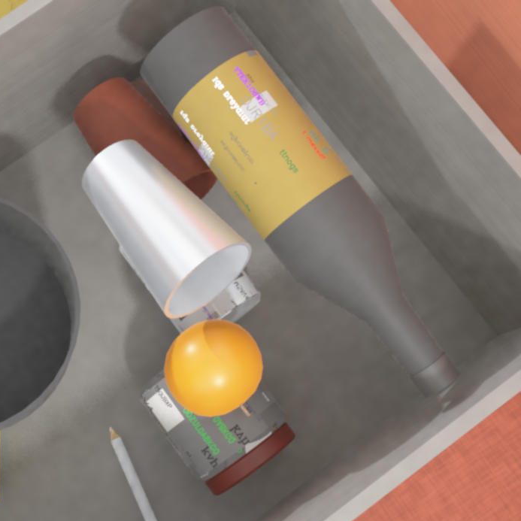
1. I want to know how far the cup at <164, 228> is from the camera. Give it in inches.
23.3
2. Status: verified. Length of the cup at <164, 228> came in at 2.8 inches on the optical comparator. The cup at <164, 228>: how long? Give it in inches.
2.8
